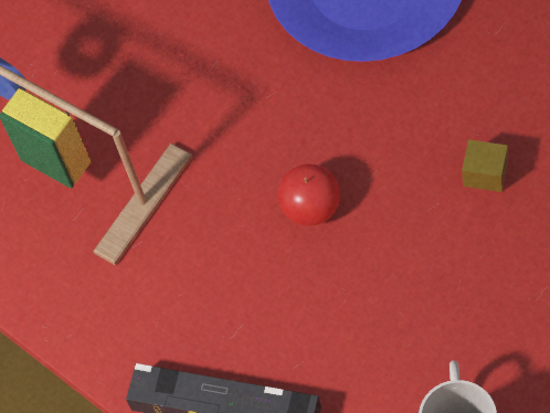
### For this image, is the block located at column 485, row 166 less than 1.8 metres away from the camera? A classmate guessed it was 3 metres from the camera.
nope

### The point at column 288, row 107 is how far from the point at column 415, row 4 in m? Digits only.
0.2

